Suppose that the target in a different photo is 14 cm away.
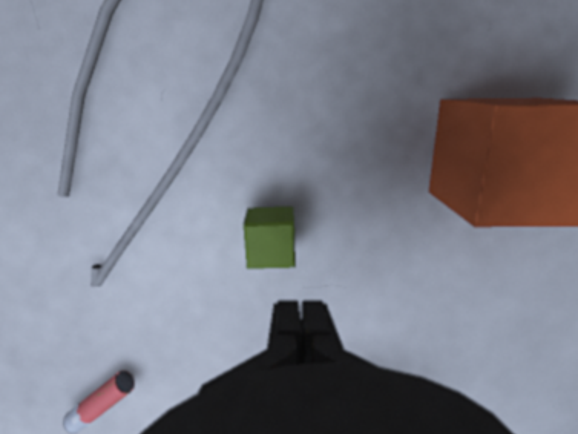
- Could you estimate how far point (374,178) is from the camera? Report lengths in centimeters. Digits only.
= 18
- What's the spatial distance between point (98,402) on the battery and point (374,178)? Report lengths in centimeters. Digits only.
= 21
